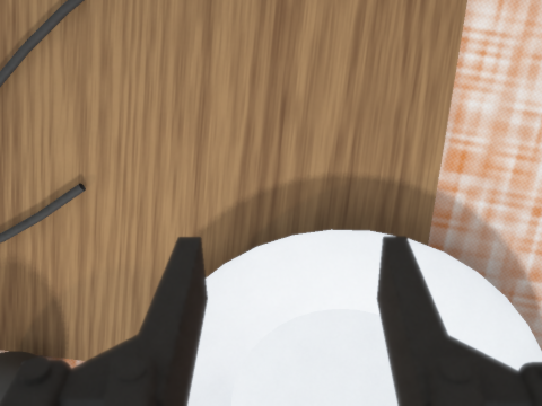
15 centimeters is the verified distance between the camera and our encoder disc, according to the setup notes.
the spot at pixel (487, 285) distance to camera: 23 centimeters
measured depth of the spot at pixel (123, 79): 24 centimeters
